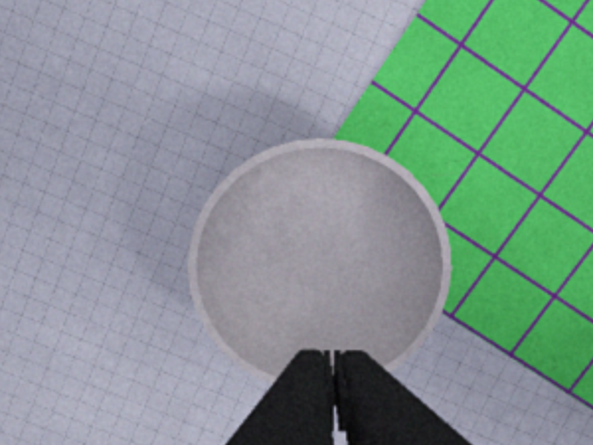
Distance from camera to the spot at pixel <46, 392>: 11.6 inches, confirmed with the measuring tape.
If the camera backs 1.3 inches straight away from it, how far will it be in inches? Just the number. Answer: 12.9
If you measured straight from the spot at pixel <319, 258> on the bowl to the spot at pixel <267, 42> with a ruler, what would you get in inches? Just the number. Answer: 3.3
